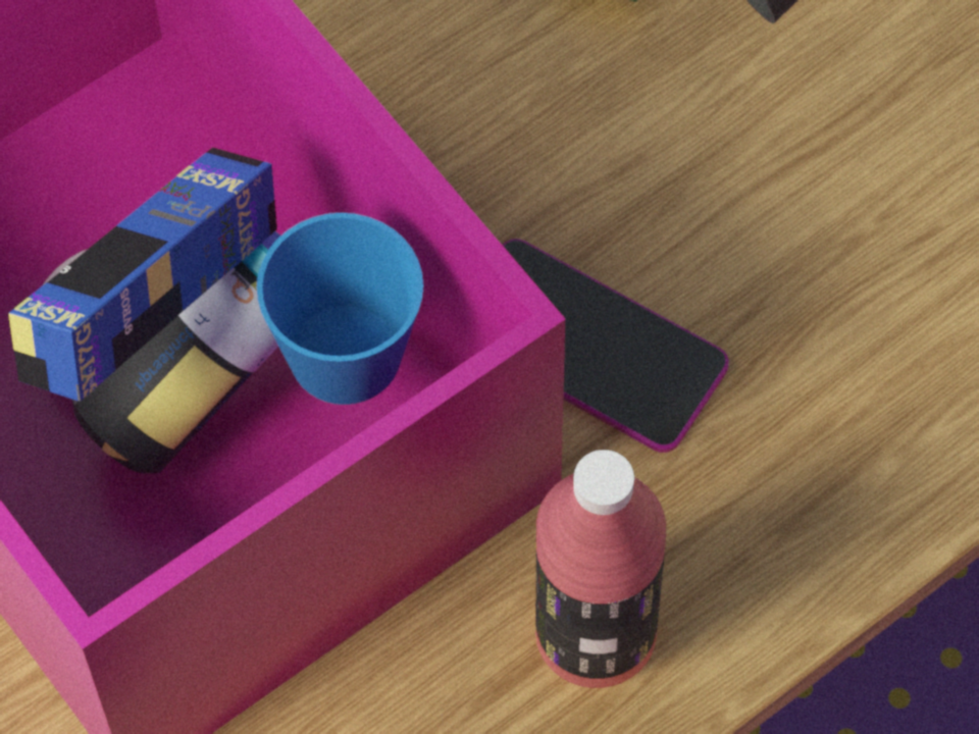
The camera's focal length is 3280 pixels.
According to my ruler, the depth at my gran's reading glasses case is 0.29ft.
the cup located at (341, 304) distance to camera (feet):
6
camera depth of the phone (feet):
6
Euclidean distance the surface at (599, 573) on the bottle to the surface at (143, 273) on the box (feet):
1
